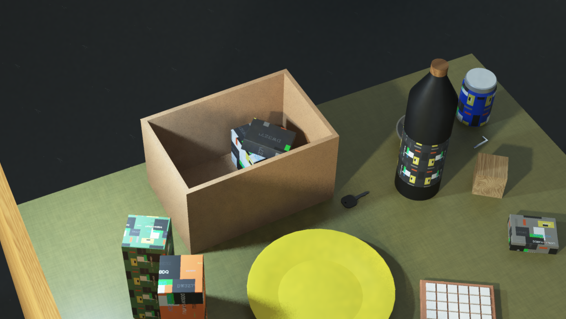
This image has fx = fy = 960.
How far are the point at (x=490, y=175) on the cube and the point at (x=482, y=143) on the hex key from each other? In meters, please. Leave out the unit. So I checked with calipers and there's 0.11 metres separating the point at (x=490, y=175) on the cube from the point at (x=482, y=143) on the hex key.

0.11

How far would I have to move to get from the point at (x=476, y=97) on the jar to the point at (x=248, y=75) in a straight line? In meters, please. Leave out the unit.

0.95

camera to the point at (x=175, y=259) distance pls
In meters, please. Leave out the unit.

1.12

